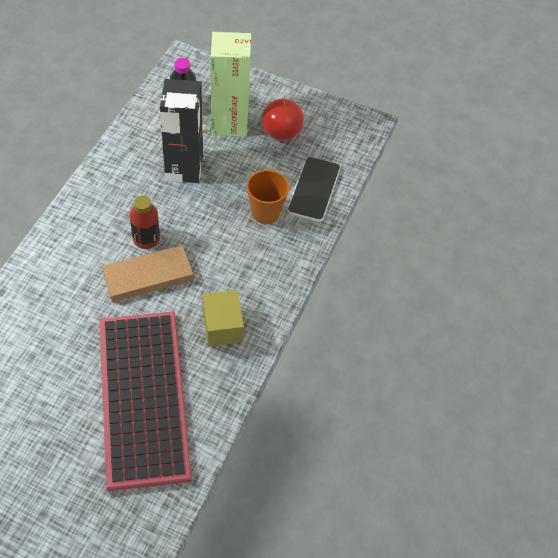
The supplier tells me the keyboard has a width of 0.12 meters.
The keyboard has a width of 0.12 meters.
